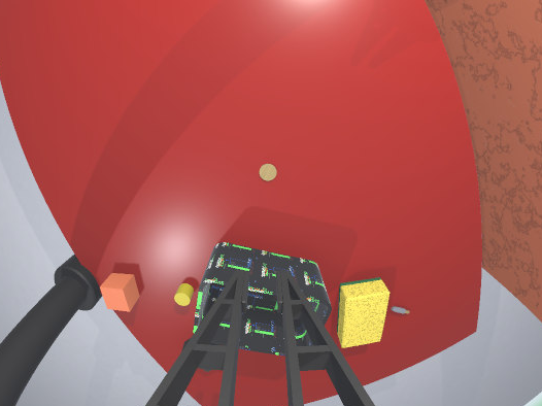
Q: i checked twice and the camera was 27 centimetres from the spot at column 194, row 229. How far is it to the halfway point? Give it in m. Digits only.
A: 0.135
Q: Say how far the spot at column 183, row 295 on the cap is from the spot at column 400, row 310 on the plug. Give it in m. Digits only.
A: 0.264
